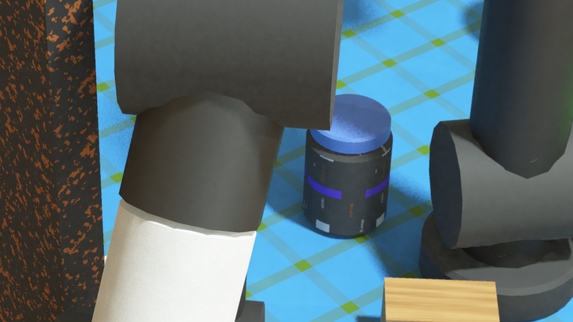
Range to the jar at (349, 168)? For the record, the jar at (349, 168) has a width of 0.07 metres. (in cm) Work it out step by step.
Actual size ≈ 7.0 cm (your figure)
Endpoints: (305, 162), (390, 167)
Size in the image = sqrt((390 - 305)^2 + (167 - 162)^2) = 85 px
Focal length ≈ 1720 px
Distance from the camera = focal length * actual size / size in the image = 1720 * 7.0 / 85 = 141.6 cm
